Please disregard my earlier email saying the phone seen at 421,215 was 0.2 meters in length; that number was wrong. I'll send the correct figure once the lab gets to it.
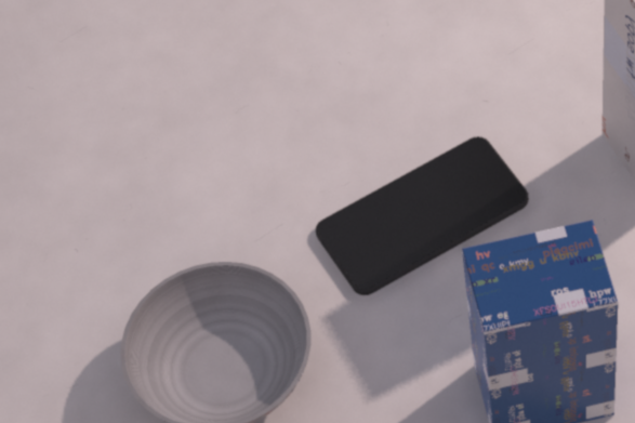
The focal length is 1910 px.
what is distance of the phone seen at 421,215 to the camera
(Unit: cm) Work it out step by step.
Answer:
True span ≈ 15.3 cm
Edge pixels: (335, 263), (507, 166)
Span in the image = √((507 - 335)² + (263 - 166)²) = 197 px
Depth = focal length · true span / span in the image = 1910 · 15.3 / 197 = 148.3 cm
